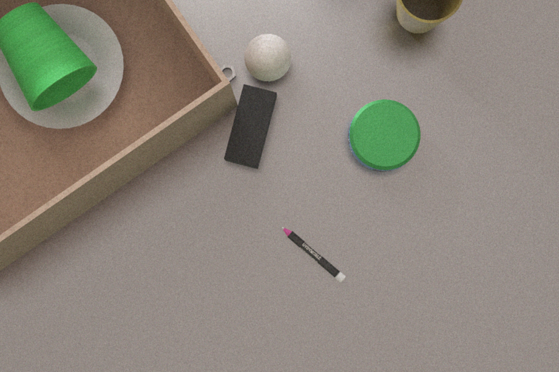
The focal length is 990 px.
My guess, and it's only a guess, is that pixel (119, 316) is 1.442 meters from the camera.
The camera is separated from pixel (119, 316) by 1.198 meters.
